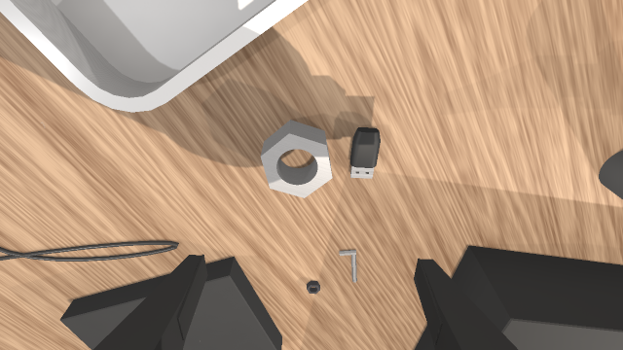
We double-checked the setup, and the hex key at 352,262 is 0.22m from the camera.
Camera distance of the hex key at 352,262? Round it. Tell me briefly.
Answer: Based on your figure, 0.22m.
